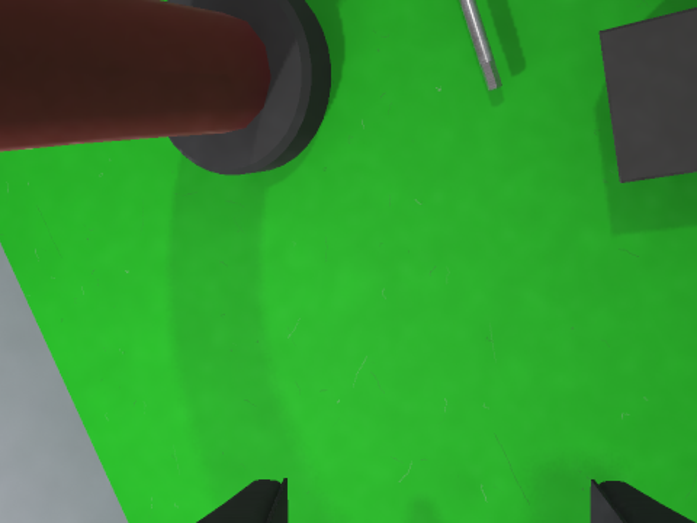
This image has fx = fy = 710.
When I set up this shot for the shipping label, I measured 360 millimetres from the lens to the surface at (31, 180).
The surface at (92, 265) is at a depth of 351 millimetres.
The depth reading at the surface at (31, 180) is 360 millimetres.
